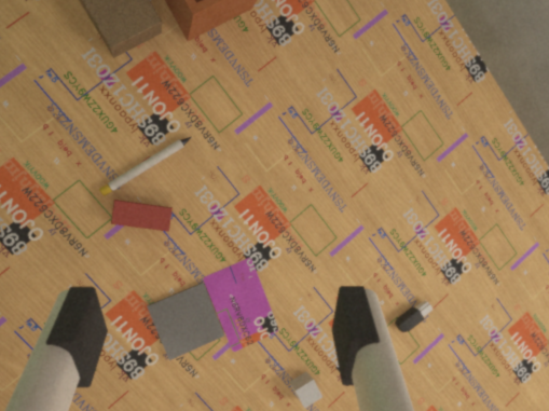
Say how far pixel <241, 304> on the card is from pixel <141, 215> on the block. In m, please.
0.137 m.
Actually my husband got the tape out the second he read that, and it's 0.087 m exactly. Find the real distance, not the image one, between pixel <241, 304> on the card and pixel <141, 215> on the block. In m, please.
0.087 m.
